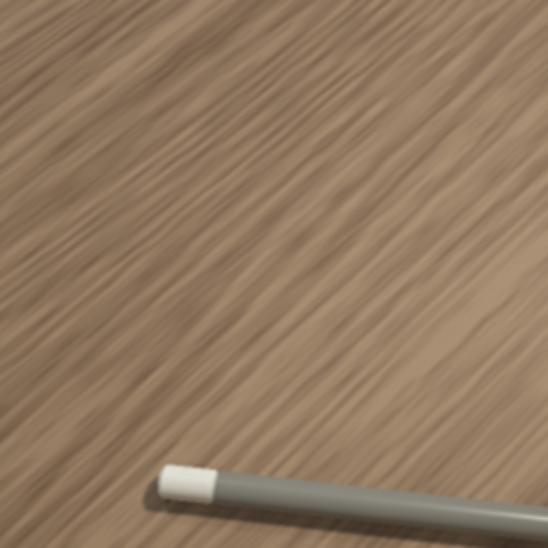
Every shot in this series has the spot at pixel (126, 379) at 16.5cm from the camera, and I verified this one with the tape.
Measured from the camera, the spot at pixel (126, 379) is 16.5cm away.
